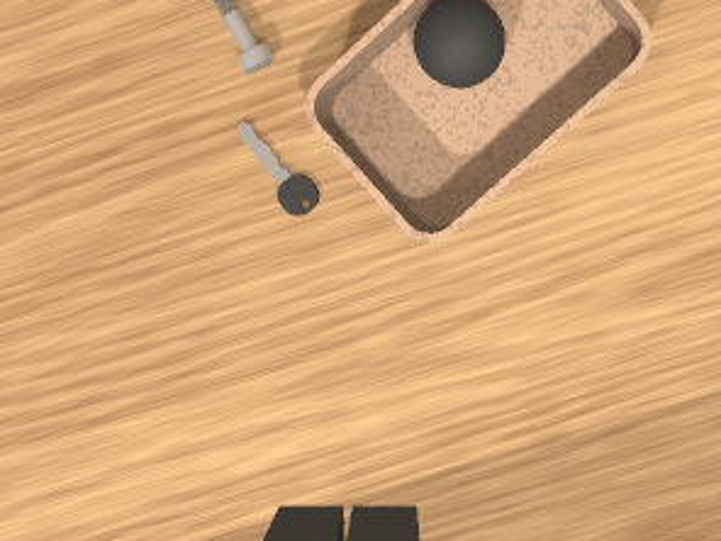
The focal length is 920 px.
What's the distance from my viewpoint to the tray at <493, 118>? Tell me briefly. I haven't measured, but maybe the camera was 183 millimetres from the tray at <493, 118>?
410 millimetres or so.
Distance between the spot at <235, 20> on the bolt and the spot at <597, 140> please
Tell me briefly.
Straight line: 172 millimetres.
